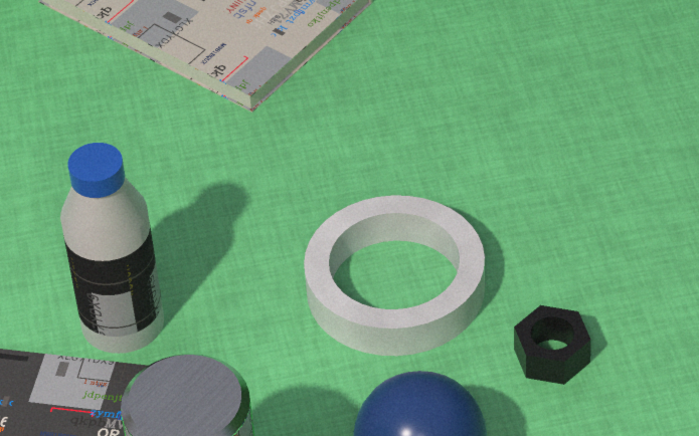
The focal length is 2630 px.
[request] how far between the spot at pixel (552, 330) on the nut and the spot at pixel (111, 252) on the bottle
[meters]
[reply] 0.26
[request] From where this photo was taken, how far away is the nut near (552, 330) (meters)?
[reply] 1.5
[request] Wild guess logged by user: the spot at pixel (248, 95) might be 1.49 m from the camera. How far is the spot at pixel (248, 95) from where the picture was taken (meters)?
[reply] 1.64
